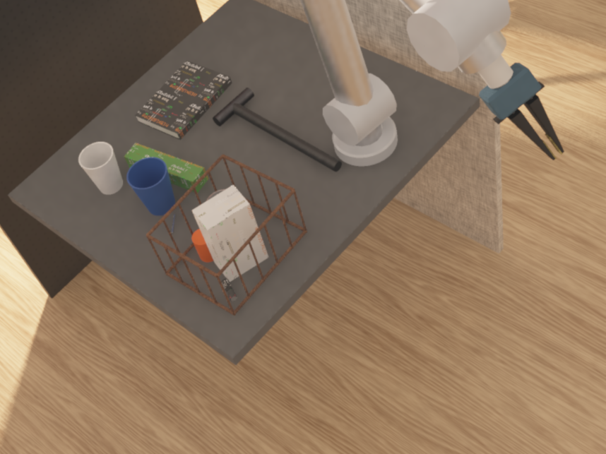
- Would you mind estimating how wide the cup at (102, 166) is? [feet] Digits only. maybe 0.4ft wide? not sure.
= 0.2
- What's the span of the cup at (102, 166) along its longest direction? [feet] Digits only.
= 0.4
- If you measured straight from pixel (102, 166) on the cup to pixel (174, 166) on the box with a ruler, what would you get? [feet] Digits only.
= 0.5
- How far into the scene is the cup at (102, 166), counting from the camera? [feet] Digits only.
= 6.8
